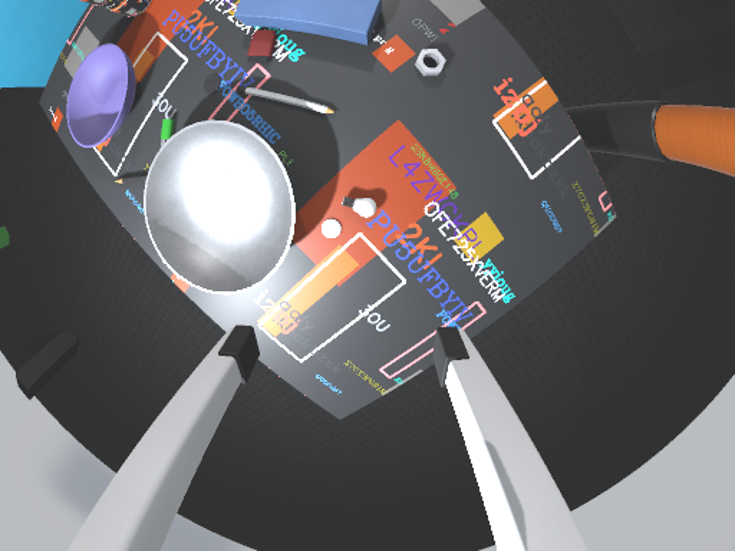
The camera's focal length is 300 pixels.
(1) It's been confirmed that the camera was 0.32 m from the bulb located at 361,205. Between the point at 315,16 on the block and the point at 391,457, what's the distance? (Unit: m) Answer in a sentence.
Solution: The point at 315,16 on the block and the point at 391,457 are 2.022 m apart.
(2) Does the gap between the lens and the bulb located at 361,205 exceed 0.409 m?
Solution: no
